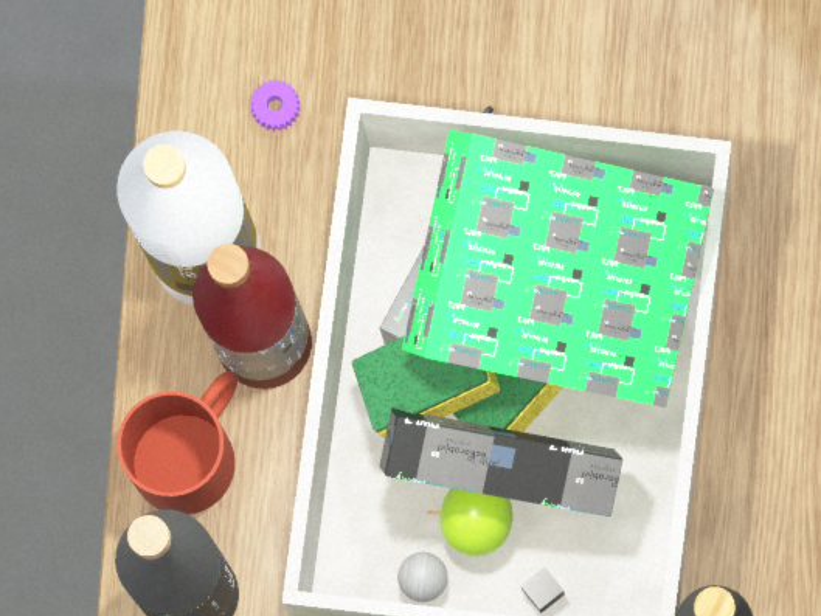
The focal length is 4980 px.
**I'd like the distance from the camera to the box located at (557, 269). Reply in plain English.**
It's roughly 3.79 metres from the lens.

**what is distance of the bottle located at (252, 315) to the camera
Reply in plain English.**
That's 3.75 metres.

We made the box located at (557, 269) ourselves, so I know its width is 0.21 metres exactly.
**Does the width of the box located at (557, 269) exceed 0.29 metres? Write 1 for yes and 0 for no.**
0

